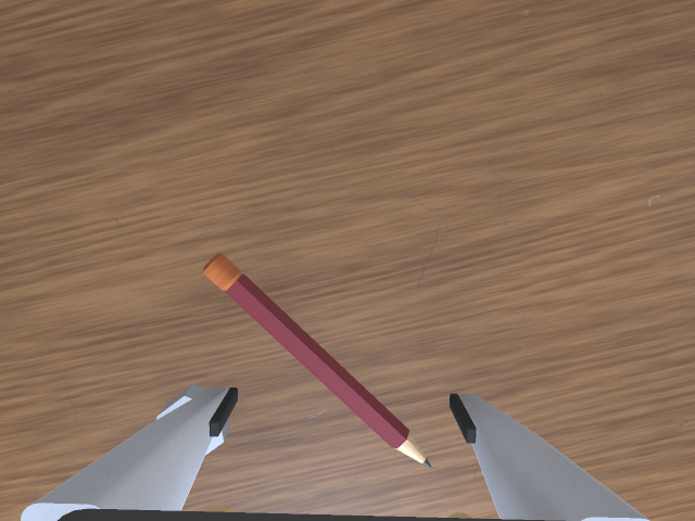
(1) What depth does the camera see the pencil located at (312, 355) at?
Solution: 0.159 metres
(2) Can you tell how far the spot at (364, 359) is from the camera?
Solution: 0.168 metres
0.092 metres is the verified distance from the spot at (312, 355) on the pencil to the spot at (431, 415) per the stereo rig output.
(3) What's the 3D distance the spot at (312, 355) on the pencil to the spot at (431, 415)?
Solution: 0.092 metres
